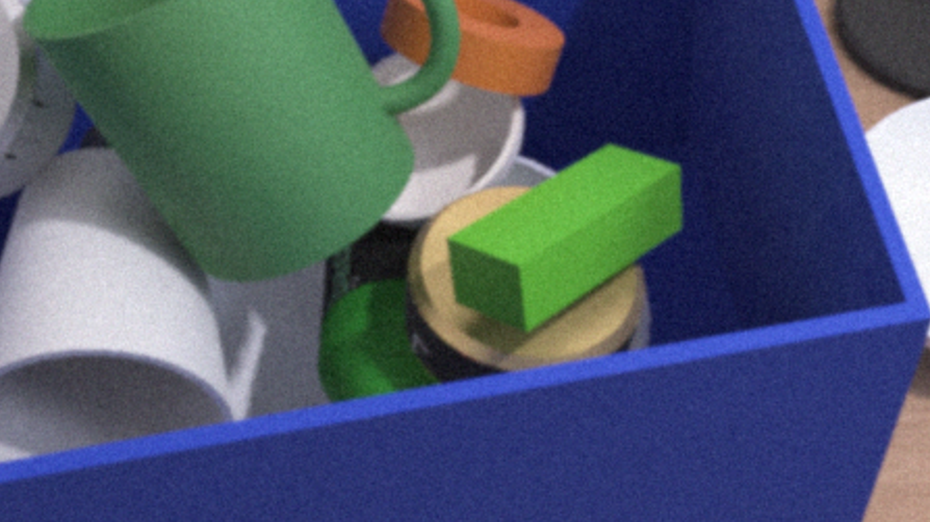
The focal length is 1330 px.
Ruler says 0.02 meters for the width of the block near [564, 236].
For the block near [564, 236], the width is 0.02 meters.
